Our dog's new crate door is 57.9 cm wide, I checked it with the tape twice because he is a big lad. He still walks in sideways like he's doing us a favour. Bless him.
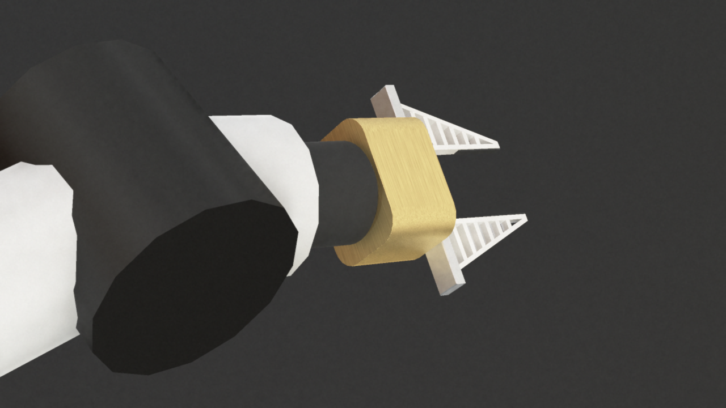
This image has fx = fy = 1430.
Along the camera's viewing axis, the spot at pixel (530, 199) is 179.2 cm out.
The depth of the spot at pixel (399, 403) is 162.9 cm.
